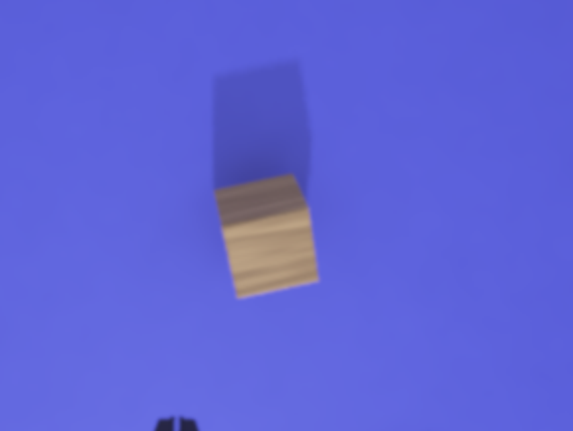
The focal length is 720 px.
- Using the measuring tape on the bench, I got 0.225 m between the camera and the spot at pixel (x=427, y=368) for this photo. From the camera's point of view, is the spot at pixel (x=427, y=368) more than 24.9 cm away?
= Nope.
